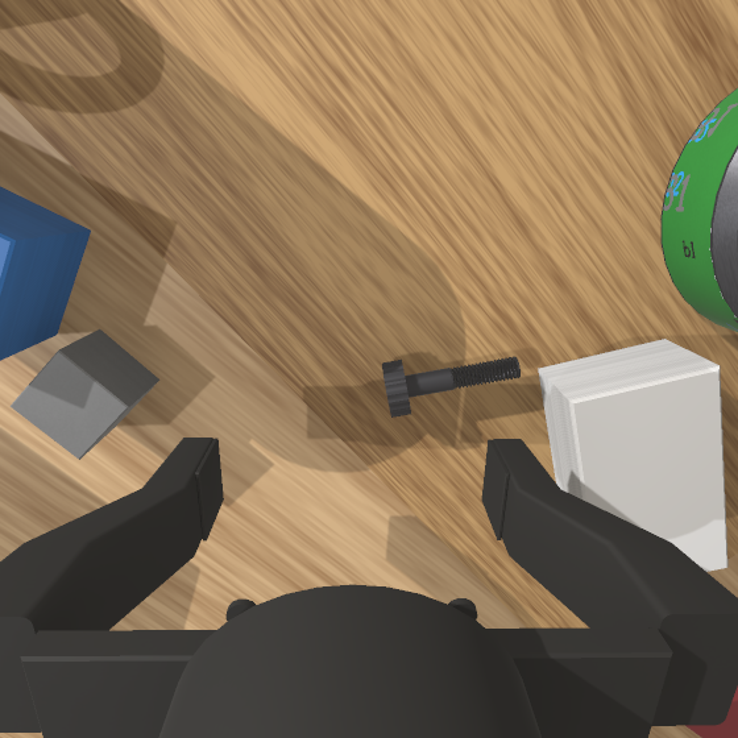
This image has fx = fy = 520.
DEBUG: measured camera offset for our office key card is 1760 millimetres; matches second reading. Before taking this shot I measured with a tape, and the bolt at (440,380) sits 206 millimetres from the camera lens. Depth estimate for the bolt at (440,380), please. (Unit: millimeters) The camera is 206 millimetres from the bolt at (440,380).
